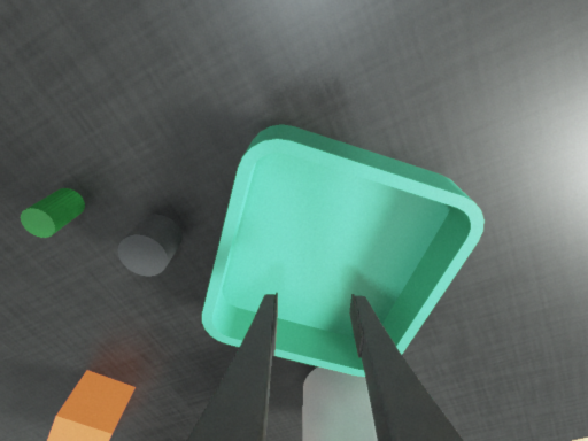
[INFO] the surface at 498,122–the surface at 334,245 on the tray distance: 94 millimeters
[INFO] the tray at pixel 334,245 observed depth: 178 millimeters
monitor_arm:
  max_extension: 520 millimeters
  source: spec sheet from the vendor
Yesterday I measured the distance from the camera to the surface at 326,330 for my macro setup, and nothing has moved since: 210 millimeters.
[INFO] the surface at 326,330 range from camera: 210 millimeters
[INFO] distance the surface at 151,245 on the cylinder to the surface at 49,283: 93 millimeters
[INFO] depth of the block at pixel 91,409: 223 millimeters
